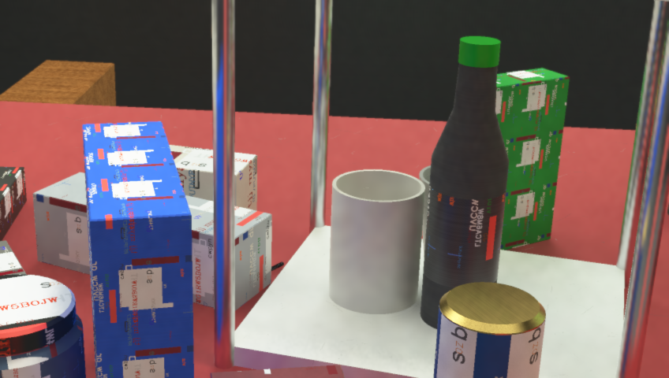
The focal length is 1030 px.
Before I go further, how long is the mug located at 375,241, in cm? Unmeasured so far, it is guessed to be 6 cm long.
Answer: 12.4
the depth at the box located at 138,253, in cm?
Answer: 55.5
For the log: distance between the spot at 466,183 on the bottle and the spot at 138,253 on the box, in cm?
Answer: 30.3
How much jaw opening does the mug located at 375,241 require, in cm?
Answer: 7.4
